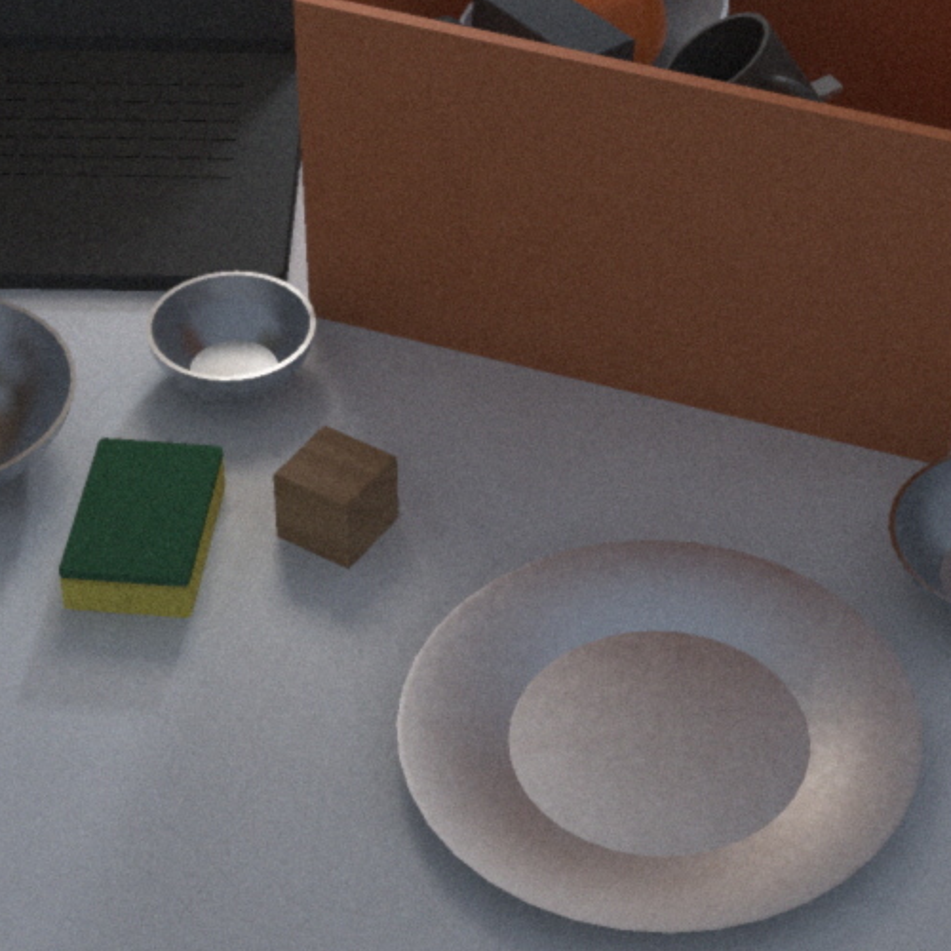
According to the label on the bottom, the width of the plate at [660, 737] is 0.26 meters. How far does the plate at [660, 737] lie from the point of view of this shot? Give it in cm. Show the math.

Actual span = 26.0 cm (from the question)
Edge pixels: (398, 736), (921, 736)
Span in the image = 921 - 398 = 523 px
Focal length ~ 3050 px
Distance = focal length * actual span / span in the image = 3050 * 26.0 / 523 = 151.6 cm
